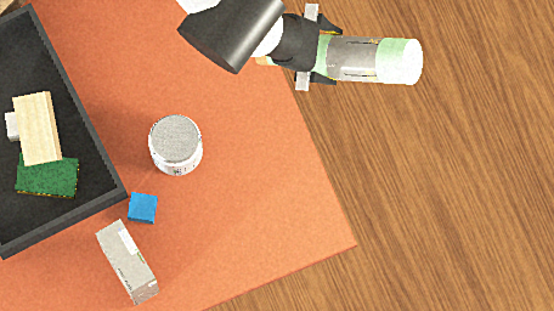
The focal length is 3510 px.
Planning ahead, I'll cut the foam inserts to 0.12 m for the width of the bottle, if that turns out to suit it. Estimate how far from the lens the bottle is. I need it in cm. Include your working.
Actual span: about 5.8 cm
Edges: (366, 80), (368, 37)
Span in pixels = sqrt((368 - 366)^2 + (80 - 37)^2) = 43 px
Depth = focal length * actual span / span in pixels = 3510 * 5.8 / 43 = 473.4 cm
